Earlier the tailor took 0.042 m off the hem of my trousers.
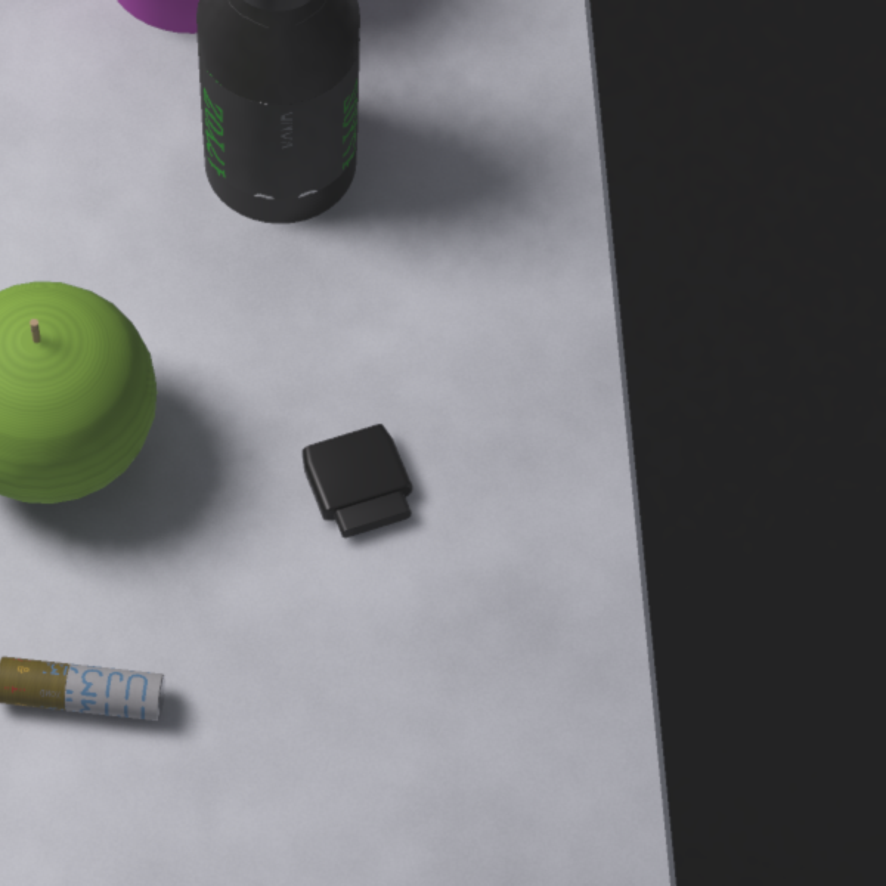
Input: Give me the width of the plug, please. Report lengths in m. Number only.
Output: 0.03
